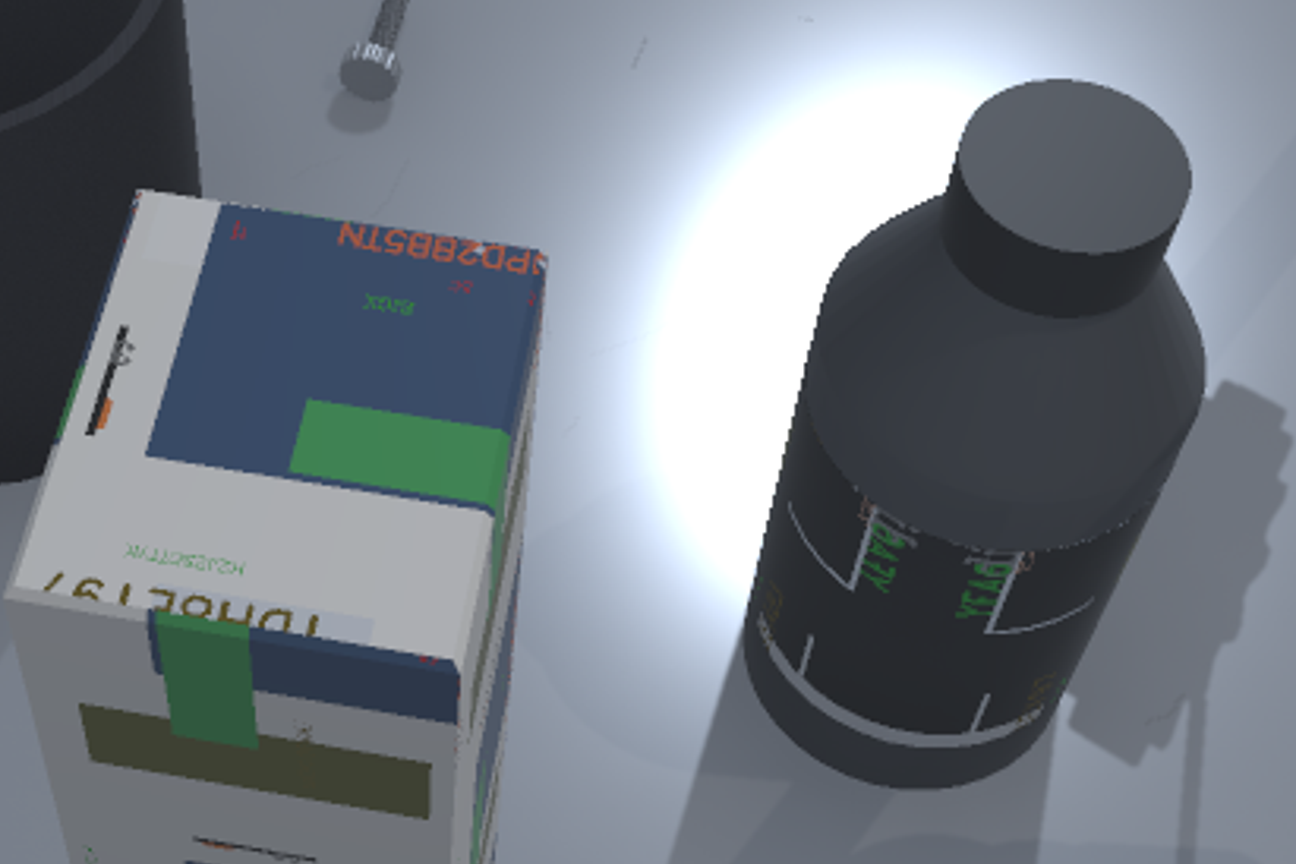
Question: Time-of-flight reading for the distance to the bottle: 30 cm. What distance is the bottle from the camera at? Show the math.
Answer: Depth = 30.0 cm (as stated)
There's nothing to calculate: the depth is 30.0 cm.
